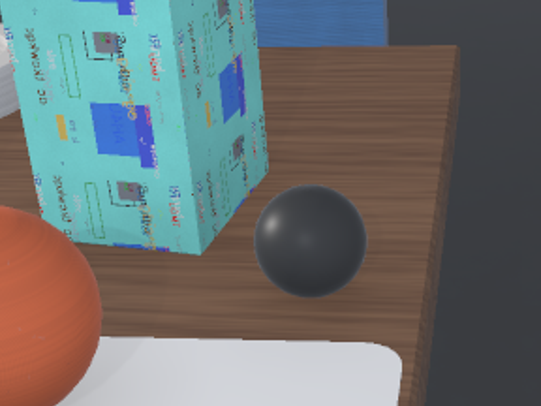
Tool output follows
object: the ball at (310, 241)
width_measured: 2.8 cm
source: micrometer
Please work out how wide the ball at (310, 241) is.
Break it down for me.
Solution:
Real span = 2.8 cm, as given
Answer: 2.8 cm
